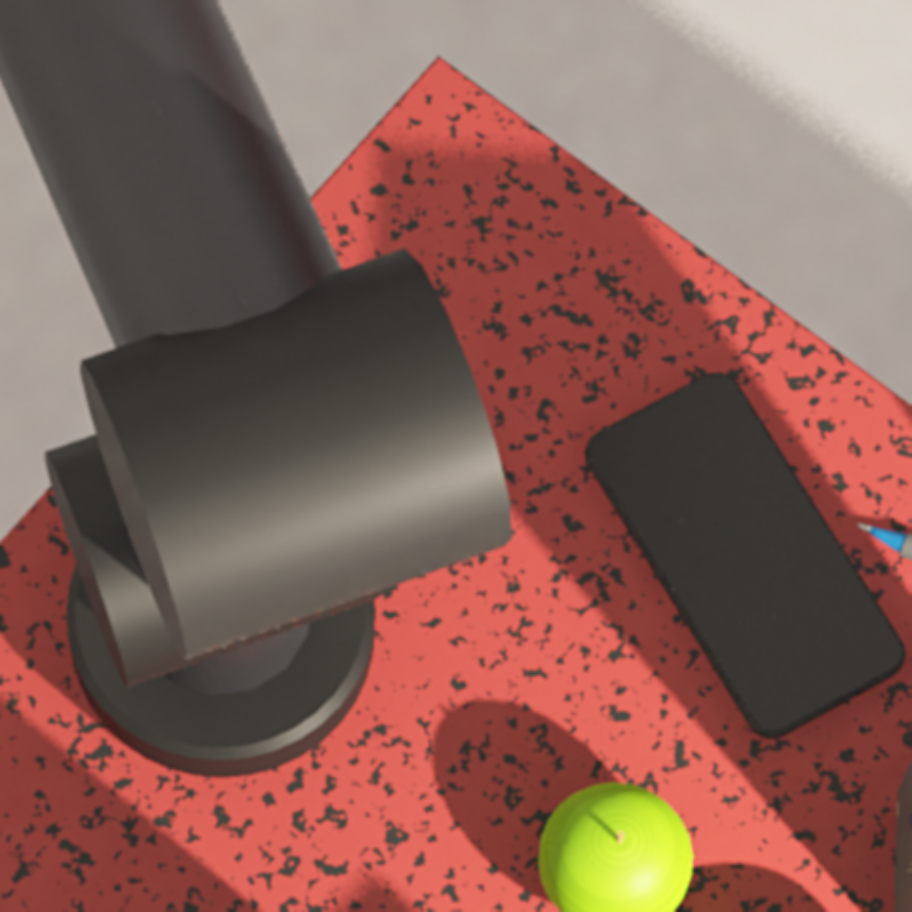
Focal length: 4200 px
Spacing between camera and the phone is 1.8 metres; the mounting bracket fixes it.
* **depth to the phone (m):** 1.8
